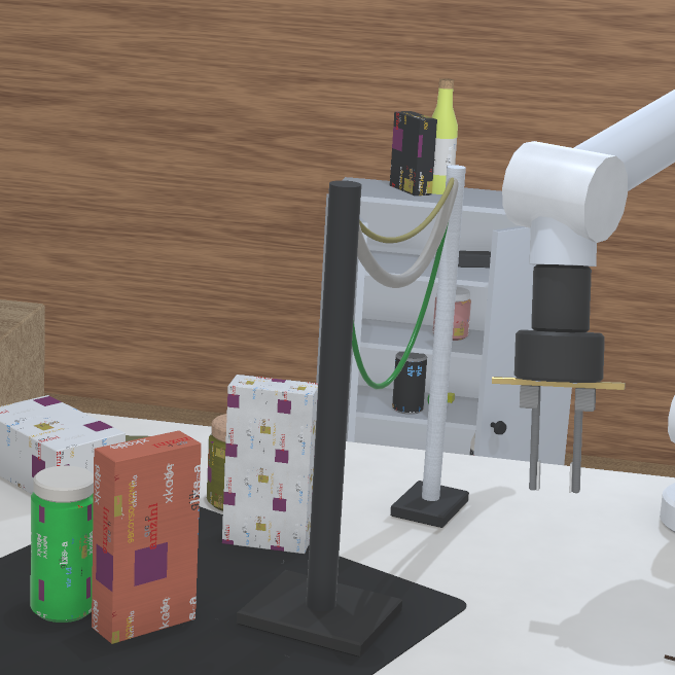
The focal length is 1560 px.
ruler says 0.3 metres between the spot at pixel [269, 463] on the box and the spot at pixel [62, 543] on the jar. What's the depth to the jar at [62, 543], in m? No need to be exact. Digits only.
1.7

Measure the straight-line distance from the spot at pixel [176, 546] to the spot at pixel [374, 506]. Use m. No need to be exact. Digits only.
0.4

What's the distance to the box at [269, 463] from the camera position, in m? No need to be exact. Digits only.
1.9

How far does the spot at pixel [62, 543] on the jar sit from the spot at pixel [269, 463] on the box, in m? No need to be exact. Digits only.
0.3

